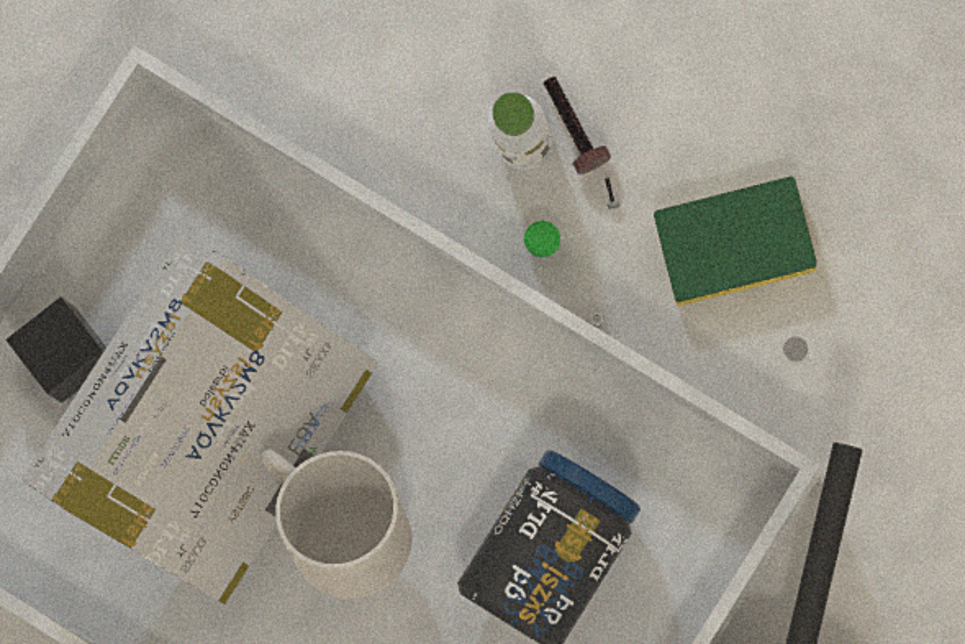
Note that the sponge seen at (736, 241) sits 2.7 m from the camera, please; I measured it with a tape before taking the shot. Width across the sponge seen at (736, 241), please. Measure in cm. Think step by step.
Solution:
Depth ≈ 270.0 cm, as given
Edge pixels: (724, 194), (747, 287)
Size in the image = √((747 − 724)² + (287 − 194)²) = 96 px
Focal length ≈ 3440 px
Physical size = depth × size in the image / focal length = 270.0 × 96 / 3440 = 7.5 cm
